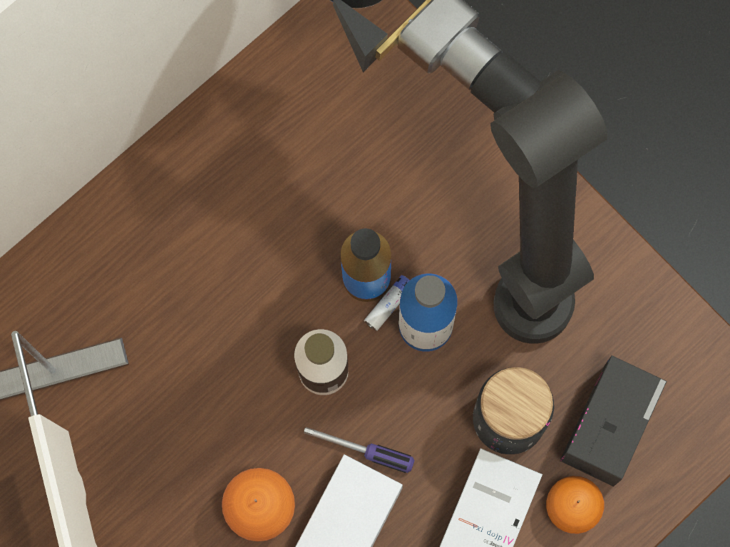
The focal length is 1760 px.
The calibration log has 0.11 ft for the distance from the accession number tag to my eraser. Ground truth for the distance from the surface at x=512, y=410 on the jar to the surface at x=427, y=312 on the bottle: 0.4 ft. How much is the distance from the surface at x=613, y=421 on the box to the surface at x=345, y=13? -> Straight line: 1.5 ft.
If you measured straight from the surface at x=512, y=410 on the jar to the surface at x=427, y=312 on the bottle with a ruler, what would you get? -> It's 0.4 ft, as stated.
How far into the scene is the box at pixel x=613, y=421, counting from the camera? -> The camera is 5.5 ft from the box at pixel x=613, y=421.
